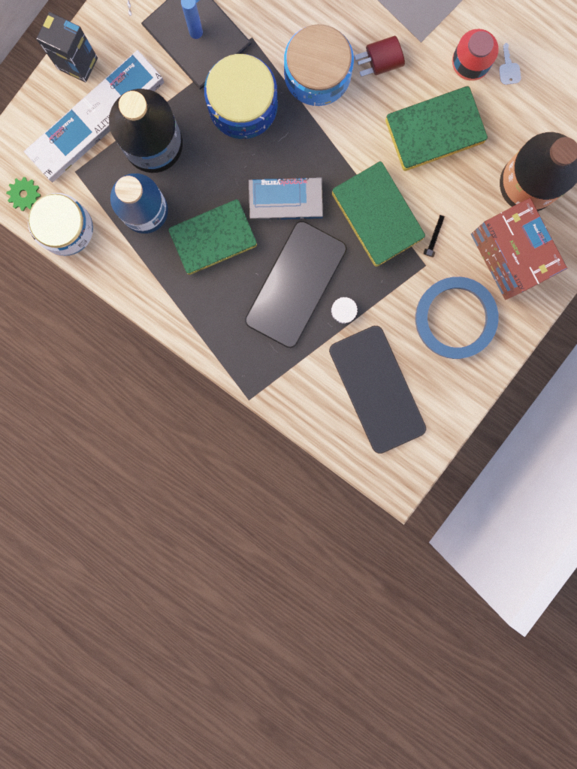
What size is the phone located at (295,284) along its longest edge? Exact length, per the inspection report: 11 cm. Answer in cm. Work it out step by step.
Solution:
Actual span = 11.0 cm (from the question)
Answer: 11.0 cm
